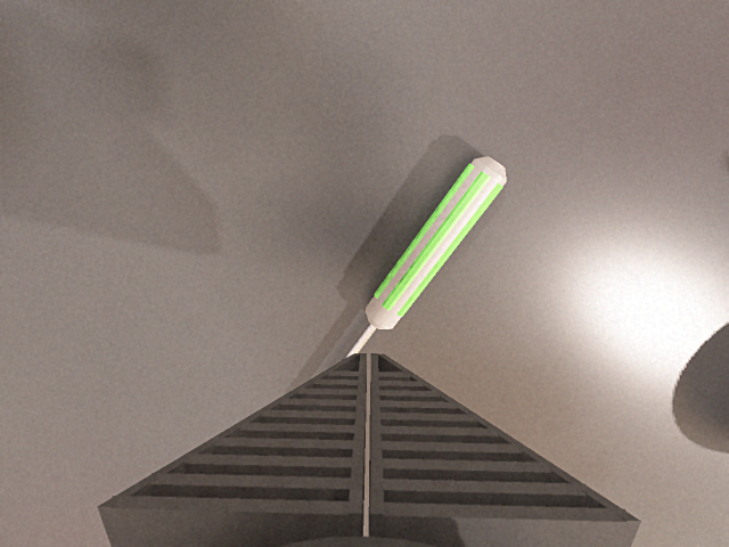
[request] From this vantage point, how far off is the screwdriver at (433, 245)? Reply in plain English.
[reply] The camera is 13.1 cm from the screwdriver at (433, 245).
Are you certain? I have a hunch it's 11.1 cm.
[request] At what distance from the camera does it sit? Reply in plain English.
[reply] The screwdriver at (433, 245) sits about 13.1 cm away.
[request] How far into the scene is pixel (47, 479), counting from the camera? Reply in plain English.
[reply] About 18.9 cm.
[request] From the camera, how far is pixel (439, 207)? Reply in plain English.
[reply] Maybe 13.1 cm.
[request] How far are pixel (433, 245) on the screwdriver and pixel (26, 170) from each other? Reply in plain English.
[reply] That's roughly 14.1 cm.
